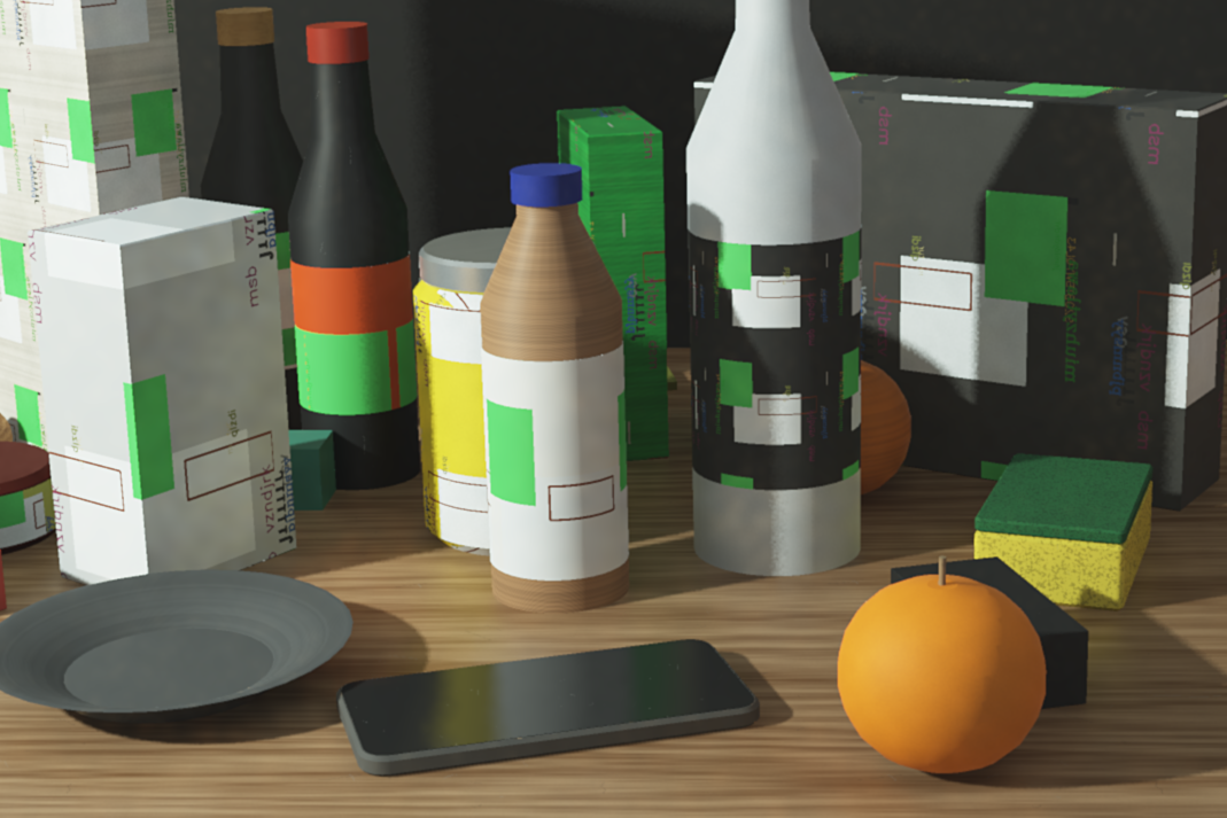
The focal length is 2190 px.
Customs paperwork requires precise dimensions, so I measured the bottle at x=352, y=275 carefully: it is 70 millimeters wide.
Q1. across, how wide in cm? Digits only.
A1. 7

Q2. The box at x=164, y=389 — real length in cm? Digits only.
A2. 19.6

